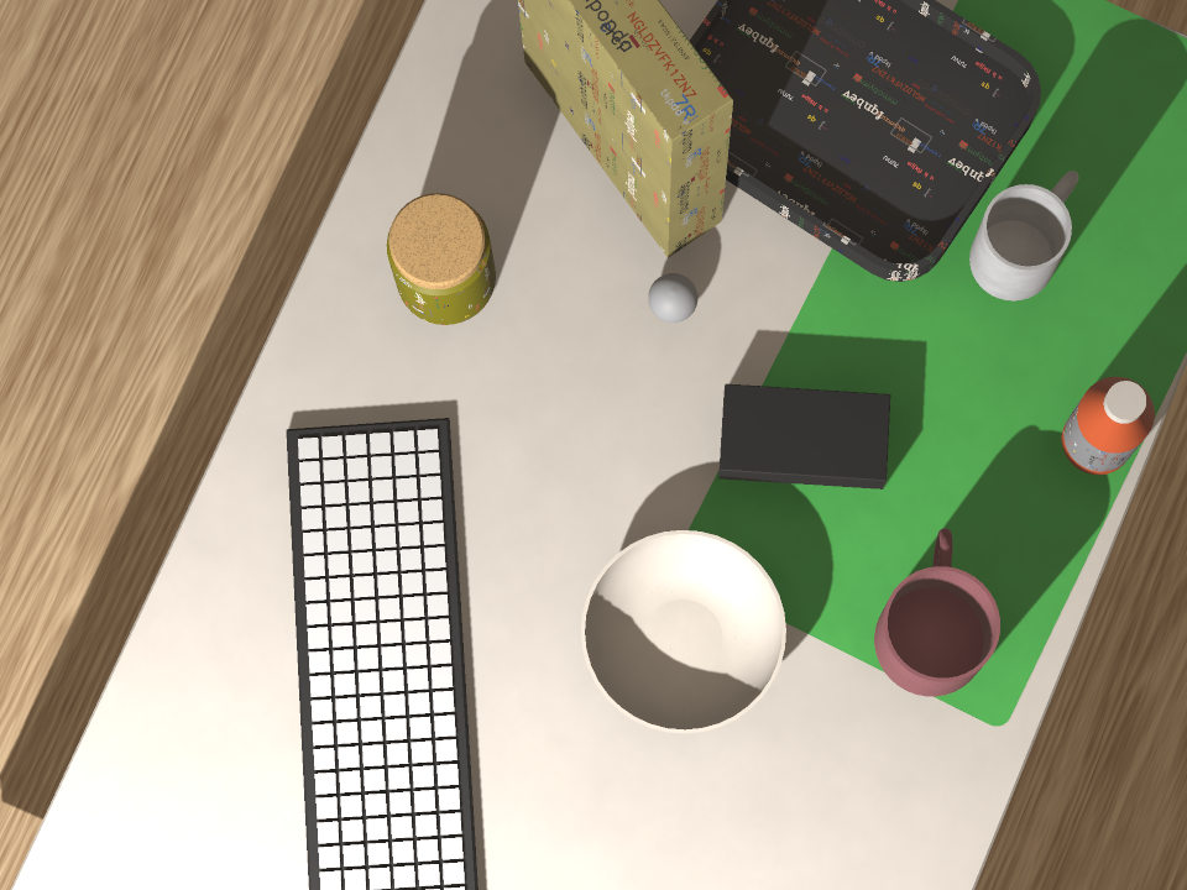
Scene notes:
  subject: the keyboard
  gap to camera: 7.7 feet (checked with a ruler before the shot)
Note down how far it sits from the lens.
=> 7.7 feet, as you mentioned.
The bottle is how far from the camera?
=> The depth is 7.4 feet.
